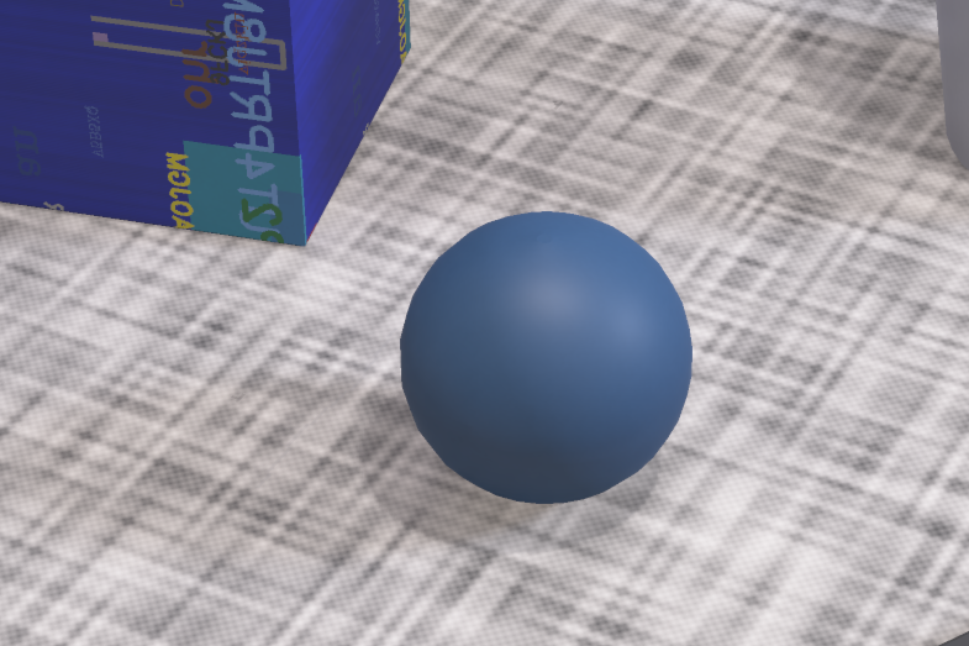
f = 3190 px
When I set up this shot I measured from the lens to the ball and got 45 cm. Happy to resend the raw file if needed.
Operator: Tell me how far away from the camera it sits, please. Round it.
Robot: 45 cm
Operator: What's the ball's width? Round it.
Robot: 4 cm
